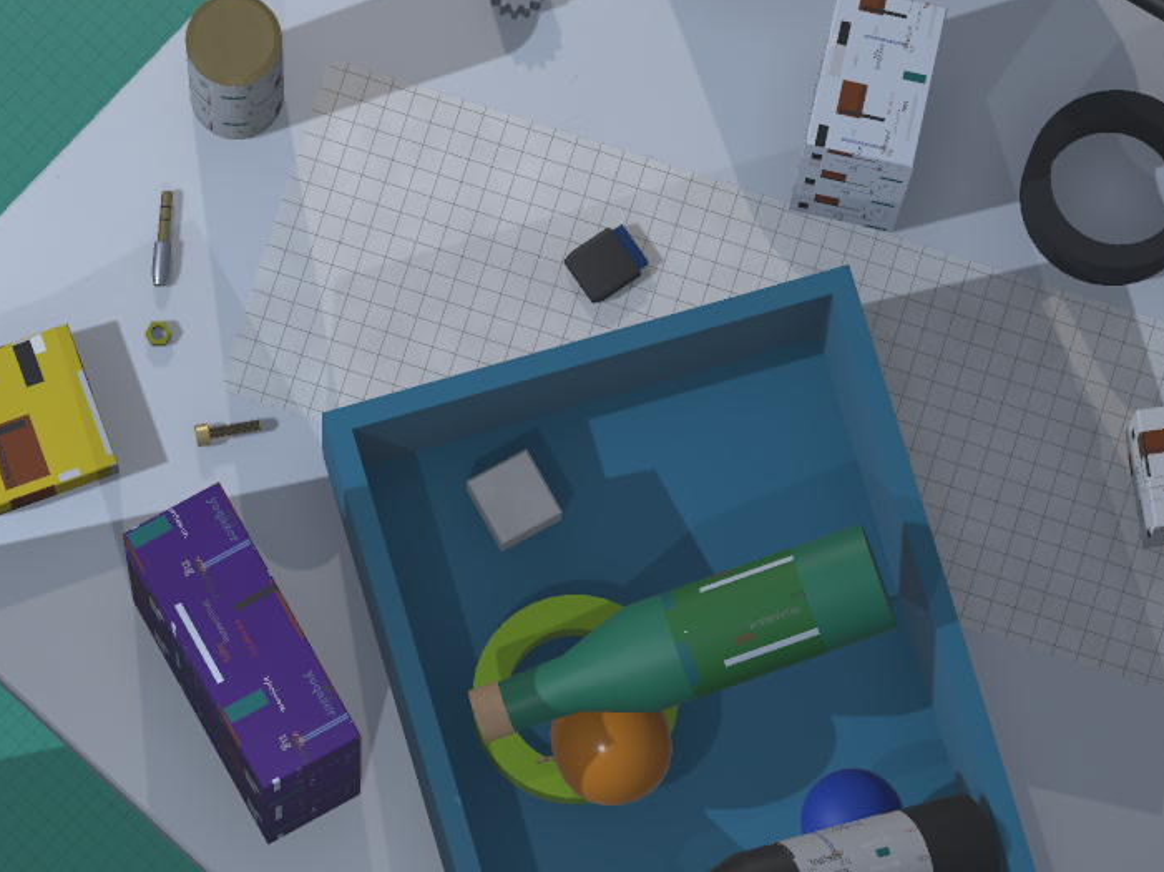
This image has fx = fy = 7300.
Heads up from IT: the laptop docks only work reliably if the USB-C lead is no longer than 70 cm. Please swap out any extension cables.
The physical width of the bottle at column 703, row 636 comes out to 6 cm.
